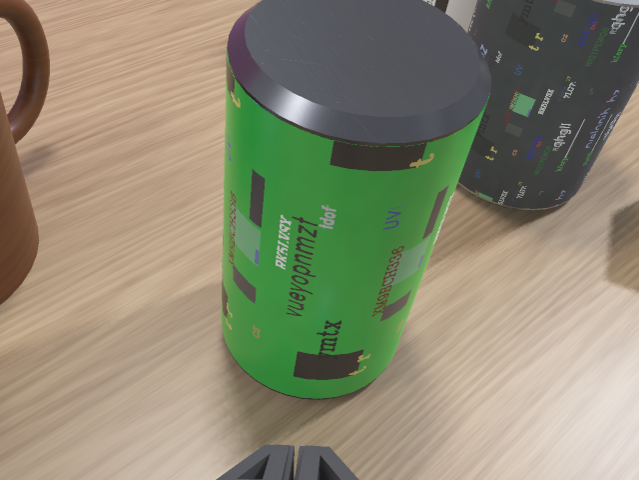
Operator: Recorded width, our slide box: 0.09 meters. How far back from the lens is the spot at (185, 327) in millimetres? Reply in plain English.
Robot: The camera sees the spot at (185, 327) at a depth of 250 mm.
